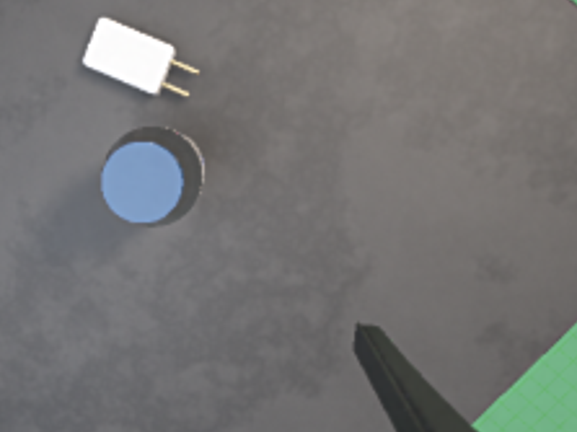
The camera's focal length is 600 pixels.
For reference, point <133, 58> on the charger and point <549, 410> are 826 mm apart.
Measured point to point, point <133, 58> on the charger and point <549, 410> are 826 mm apart.
